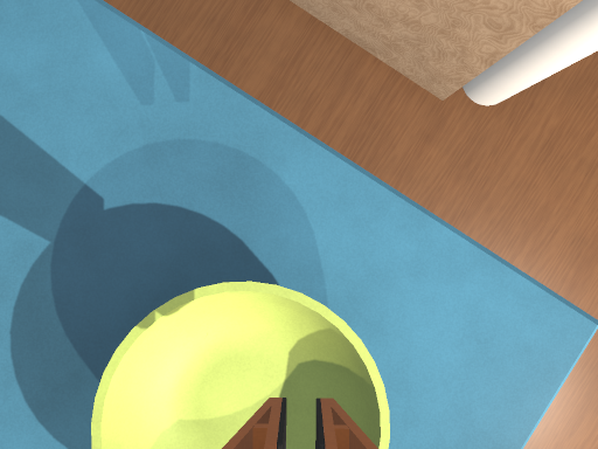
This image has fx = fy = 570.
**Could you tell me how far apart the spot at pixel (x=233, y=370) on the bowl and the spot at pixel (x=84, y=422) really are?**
5.6 cm

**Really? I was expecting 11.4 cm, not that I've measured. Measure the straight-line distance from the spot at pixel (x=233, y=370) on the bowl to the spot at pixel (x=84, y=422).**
5.6 cm

